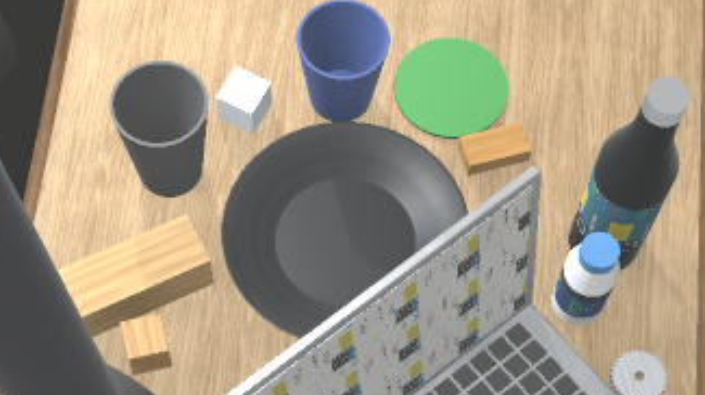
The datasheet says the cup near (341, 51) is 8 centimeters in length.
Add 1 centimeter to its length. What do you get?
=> 9 centimeters.
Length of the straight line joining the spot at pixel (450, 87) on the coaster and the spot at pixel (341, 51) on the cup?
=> Approximately 8 centimeters.
